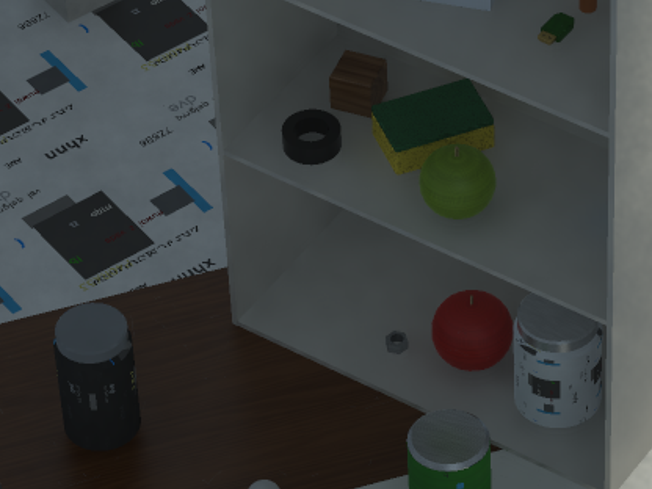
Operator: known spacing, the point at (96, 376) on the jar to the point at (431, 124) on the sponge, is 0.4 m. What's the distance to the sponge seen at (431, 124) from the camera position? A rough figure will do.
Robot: roughly 3.8 m
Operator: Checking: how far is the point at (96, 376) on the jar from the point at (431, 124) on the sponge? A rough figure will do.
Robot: 0.4 m
